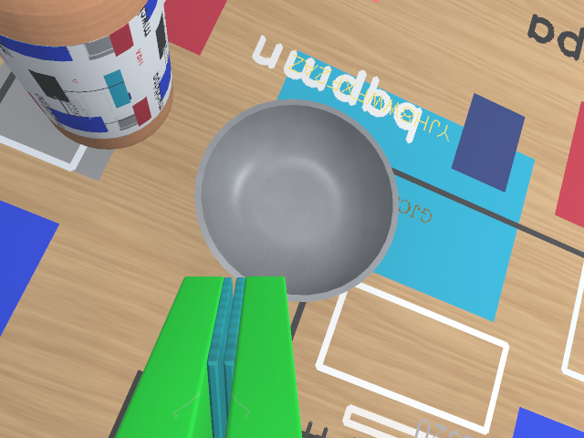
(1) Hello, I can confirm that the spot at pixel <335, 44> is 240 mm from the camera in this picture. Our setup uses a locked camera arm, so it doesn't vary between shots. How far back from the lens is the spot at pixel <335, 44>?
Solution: 240 mm
